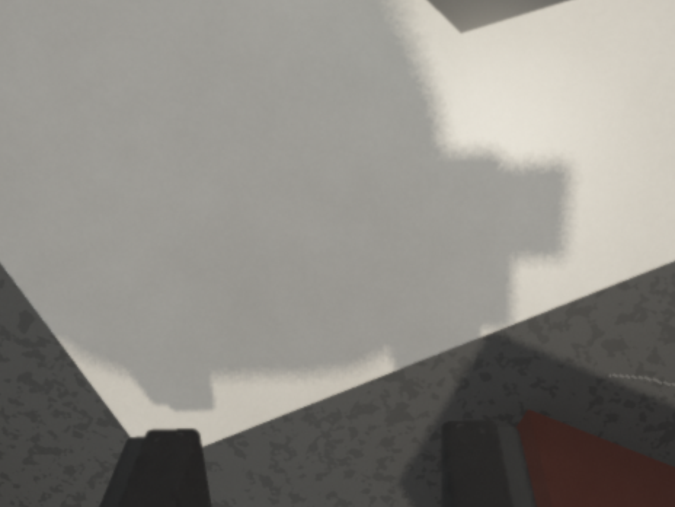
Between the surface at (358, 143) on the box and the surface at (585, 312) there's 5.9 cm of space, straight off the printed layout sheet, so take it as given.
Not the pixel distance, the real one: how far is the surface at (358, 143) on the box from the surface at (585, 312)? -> 5.9 cm
